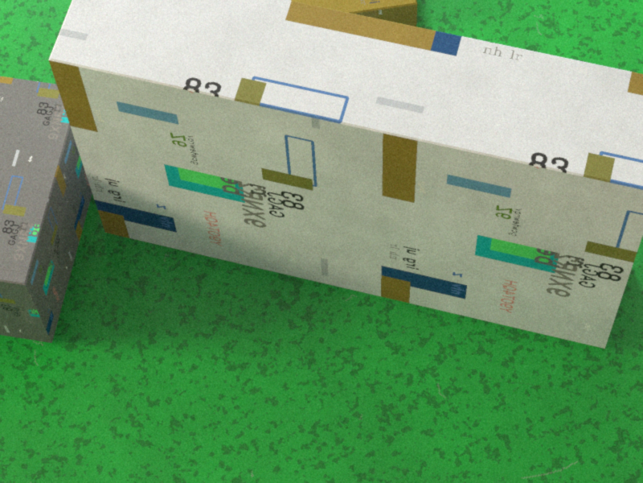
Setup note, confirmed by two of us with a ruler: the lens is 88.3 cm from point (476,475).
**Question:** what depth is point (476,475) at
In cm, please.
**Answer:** 88.3 cm

